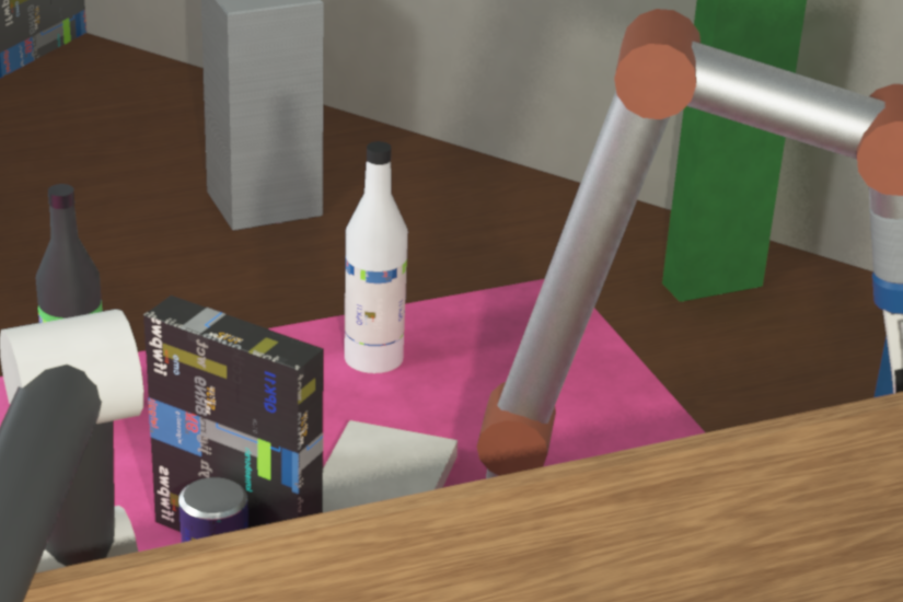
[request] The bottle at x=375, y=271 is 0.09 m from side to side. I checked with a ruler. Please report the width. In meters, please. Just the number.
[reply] 0.09
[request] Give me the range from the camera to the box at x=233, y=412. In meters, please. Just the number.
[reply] 2.63
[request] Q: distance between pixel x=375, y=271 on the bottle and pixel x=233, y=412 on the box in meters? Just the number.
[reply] 0.5
